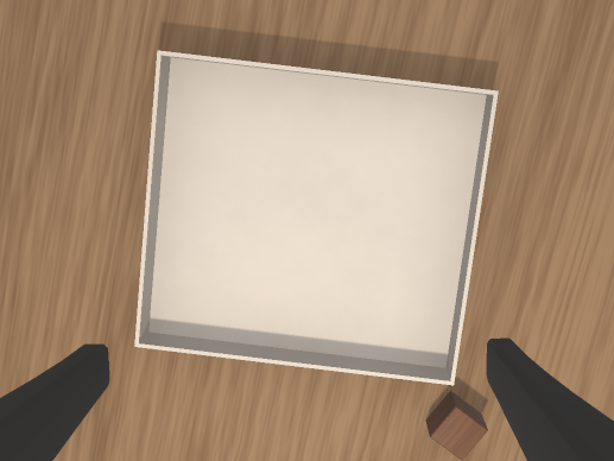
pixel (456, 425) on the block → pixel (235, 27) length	10.9 inches.
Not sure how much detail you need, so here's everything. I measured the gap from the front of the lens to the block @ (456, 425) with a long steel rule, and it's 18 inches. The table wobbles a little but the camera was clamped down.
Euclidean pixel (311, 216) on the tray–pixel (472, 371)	5.7 inches.
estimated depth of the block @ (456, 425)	18 inches.
